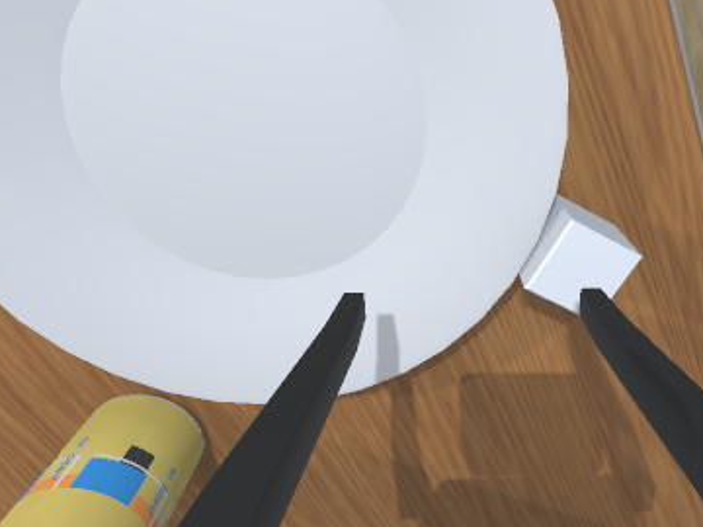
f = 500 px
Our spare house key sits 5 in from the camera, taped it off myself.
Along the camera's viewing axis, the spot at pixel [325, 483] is 11 in out.
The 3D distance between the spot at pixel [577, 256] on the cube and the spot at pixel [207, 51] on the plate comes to 6 in.
